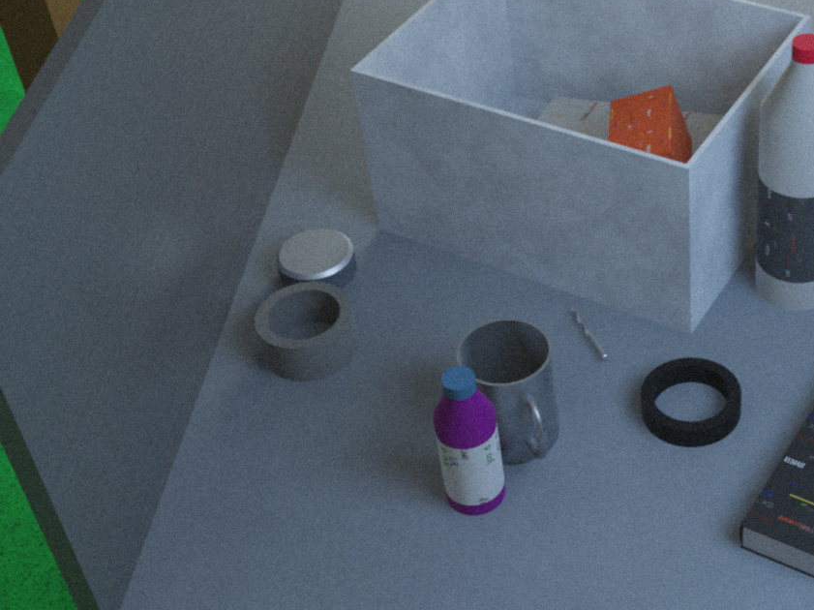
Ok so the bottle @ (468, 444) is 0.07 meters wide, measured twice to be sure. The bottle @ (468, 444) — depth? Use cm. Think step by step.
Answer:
Physical size = 7.0 cm (given)
Edge pixels: (438, 445), (497, 435)
Size in pixels = sqrt((497 - 438)^2 + (445 - 435)^2) = 60 px
Focal length ≈ 1510 px
Distance = focal length * physical size / size in pixels = 1510 * 7.0 / 60 = 176.2 cm
